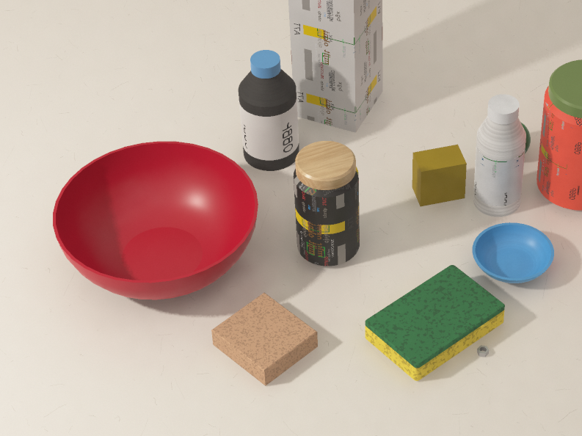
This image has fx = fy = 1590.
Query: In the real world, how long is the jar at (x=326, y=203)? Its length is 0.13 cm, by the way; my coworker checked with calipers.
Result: About 0.13 meters, going by the photo. Is 0.13 cm a typo?
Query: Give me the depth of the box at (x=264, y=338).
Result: 1.47 meters
